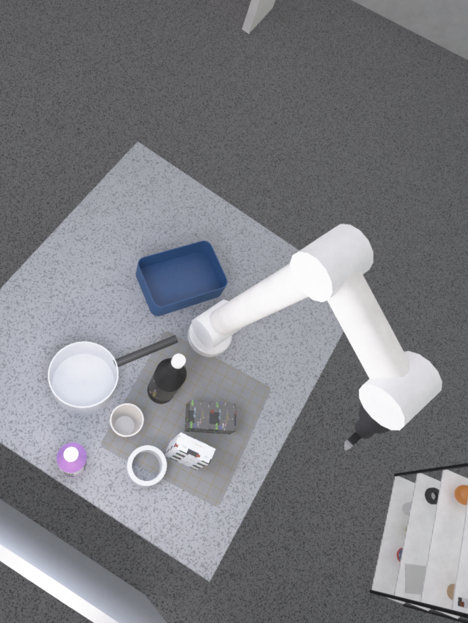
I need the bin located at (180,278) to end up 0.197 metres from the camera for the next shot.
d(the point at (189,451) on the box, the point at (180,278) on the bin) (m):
0.552
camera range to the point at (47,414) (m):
1.334
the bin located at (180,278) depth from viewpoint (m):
1.567
